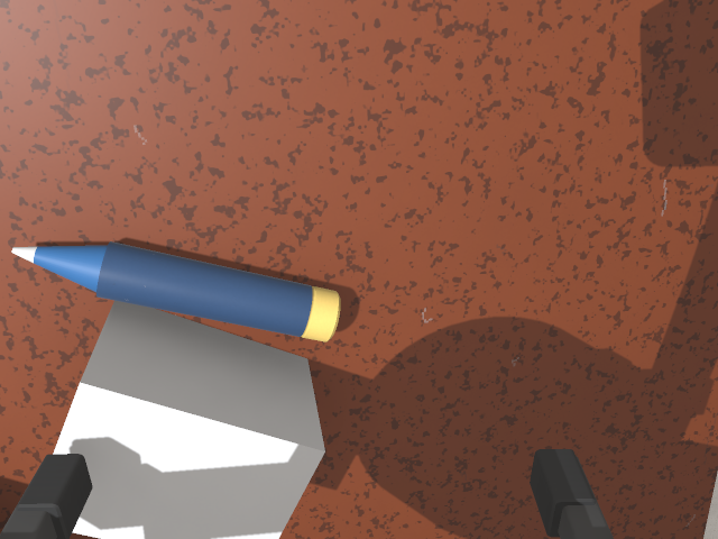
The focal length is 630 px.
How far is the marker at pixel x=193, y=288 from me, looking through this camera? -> 18 cm
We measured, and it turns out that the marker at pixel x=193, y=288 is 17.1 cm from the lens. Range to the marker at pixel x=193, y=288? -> 17.1 cm
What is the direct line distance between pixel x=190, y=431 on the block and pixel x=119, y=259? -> 5 cm
